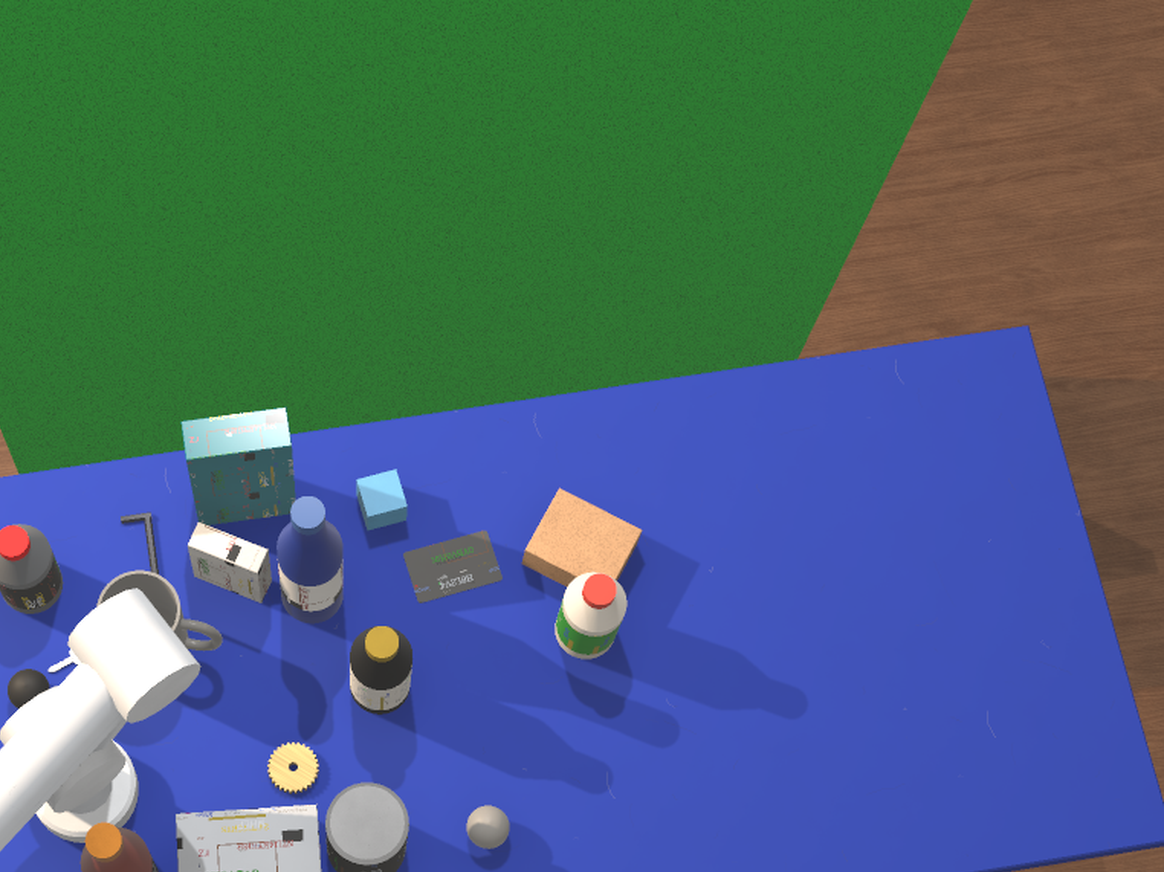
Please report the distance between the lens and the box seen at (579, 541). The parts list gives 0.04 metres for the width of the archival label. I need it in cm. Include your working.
Actual size: about 8.9 cm
Edge pixels: (539, 525), (622, 567)
Apparent size = sqrt((622 - 539)^2 + (567 - 525)^2) = 93 px
Focal length: about 2120 px
Distance = focal length * actual size / apparent size = 2120 * 8.9 / 93 = 202.9 cm
